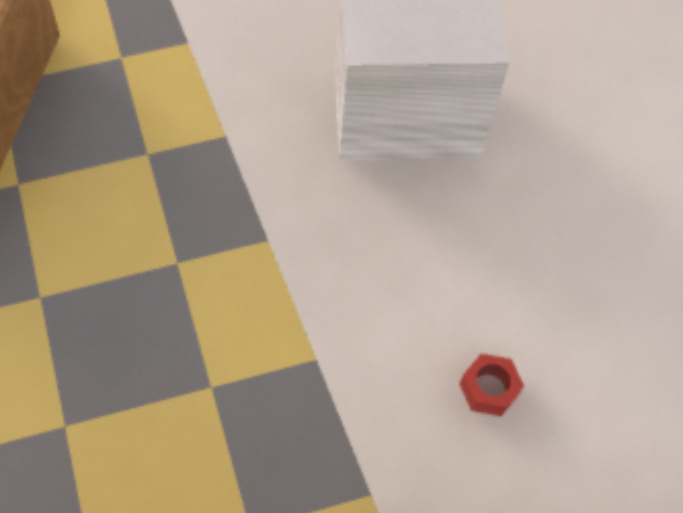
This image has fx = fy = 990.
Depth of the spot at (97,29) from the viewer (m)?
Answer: Looks like 0.226 meters.
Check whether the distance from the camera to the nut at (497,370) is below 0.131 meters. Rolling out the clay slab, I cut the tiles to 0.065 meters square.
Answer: nope
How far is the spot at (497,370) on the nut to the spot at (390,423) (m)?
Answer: Just about 0.022 meters.
